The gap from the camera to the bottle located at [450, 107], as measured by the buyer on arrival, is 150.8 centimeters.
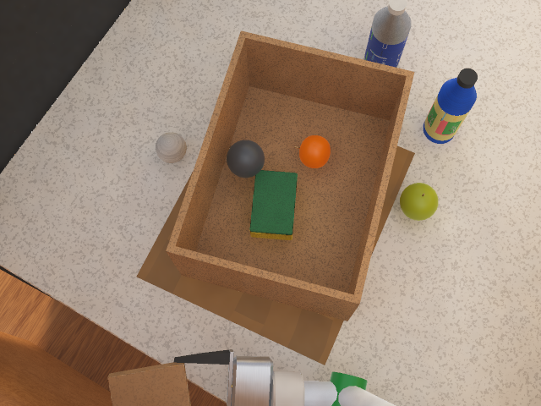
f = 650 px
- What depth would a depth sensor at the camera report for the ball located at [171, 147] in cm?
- It's 161 cm away.
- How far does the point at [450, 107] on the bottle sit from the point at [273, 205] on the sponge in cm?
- 47.3 cm
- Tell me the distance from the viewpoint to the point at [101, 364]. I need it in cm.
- Depth: 236.6 cm.
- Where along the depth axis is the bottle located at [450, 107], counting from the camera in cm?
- From what you told me, 150.8 cm.
